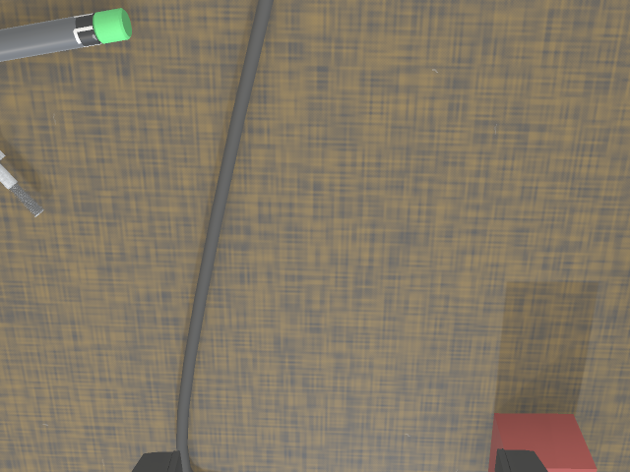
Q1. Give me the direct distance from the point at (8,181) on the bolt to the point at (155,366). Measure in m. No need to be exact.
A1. 0.13

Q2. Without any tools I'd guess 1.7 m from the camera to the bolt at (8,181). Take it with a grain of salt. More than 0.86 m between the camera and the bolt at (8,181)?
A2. nope

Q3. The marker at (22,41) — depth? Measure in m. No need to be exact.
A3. 0.33

